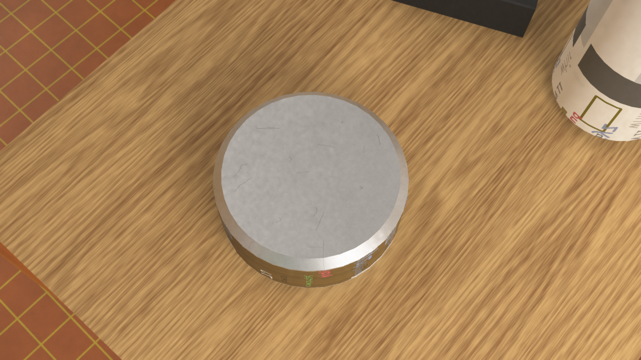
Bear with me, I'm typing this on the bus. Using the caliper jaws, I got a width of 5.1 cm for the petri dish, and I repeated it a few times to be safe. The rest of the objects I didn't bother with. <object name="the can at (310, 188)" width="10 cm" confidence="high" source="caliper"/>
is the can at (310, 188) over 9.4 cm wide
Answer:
yes
